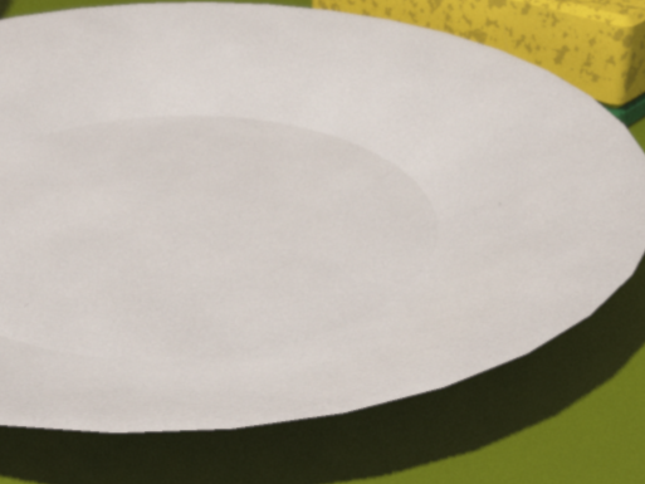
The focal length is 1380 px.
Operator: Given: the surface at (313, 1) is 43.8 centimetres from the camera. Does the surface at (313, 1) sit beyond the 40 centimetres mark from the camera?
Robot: Yes
